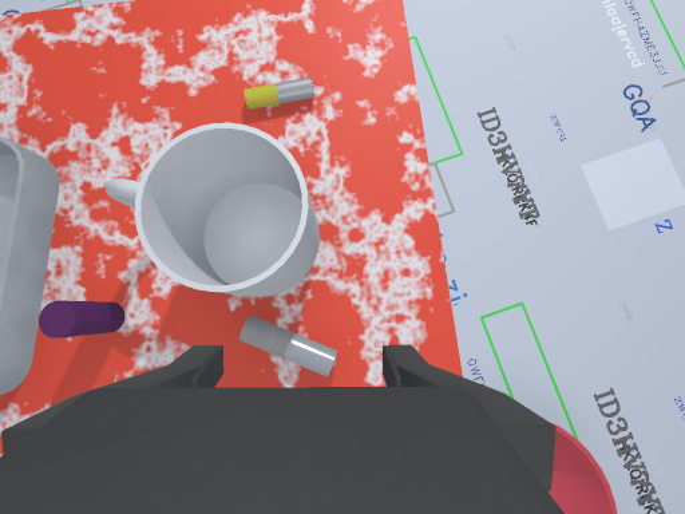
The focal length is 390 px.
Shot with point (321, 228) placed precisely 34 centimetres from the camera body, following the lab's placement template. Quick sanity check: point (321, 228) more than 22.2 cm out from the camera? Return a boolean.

True

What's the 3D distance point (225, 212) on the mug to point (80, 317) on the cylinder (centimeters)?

Roughly 13.2 cm.

